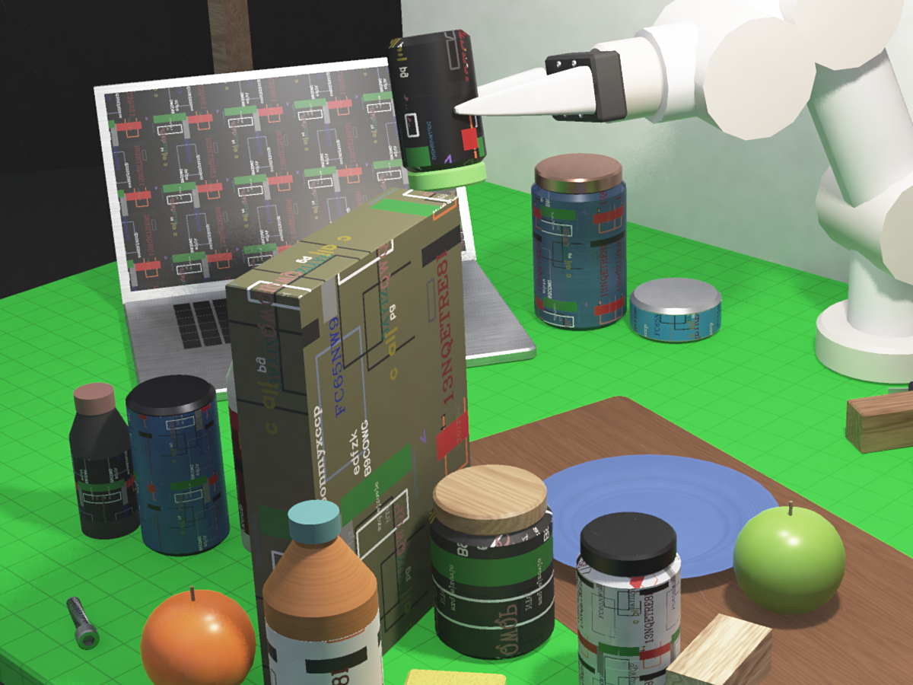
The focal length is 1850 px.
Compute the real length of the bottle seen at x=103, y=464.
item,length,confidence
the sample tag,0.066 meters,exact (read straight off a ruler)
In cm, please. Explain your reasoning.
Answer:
Depth: about 139.0 cm
Edge pixels: (92, 383), (111, 538)
Size in the image = sqrt((111 - 92)^2 + (538 - 383)^2) = 156 px
Actual size = depth * size in the image / focal length = 139.0 * 156 / 1850 = 11.7 cm
